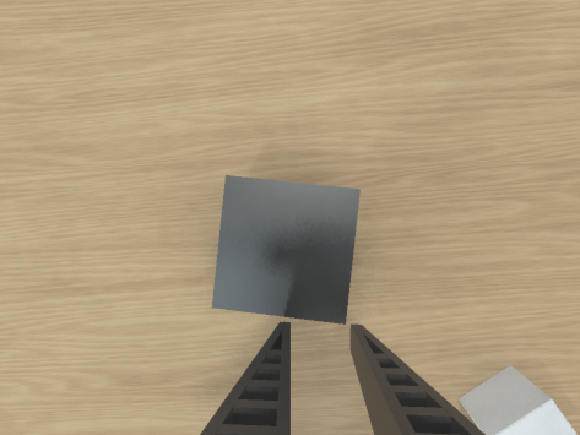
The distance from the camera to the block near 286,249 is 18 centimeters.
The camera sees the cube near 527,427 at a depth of 21.1 centimeters.
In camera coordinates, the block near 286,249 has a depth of 18 centimeters.
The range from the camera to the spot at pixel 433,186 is 24.1 centimeters.
